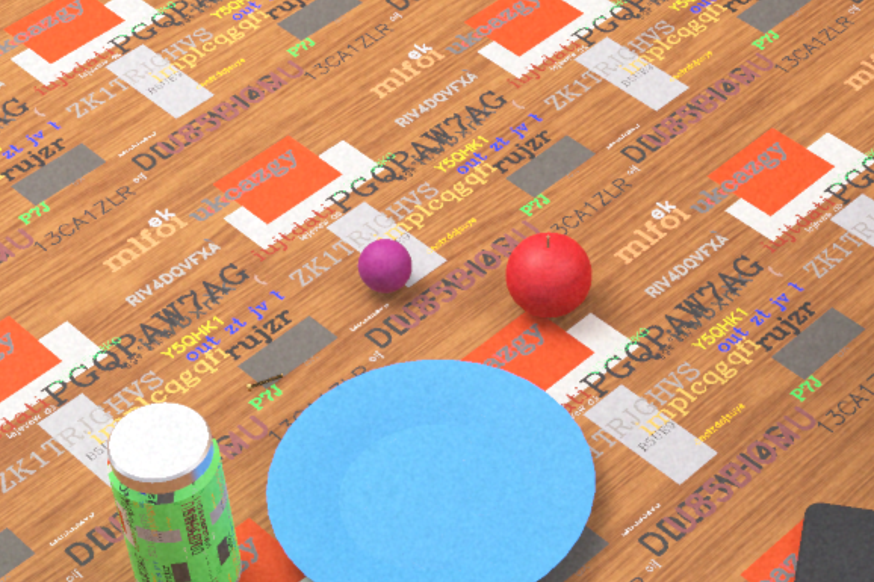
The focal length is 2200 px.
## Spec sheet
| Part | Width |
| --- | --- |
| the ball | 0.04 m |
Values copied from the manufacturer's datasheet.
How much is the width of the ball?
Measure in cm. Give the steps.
Actual size = 4.0 cm (as stated)
There's nothing to calculate: the width is 4.0 cm.
